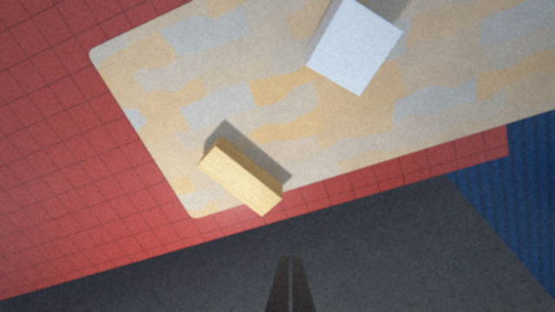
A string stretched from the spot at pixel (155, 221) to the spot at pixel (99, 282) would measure 0.723m.
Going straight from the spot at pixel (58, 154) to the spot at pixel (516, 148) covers 1.58m.
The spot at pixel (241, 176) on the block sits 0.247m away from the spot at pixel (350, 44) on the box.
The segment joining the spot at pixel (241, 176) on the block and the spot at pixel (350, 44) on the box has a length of 0.247m.
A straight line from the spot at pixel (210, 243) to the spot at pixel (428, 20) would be 0.892m long.
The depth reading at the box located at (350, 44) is 0.336m.
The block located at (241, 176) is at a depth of 0.476m.
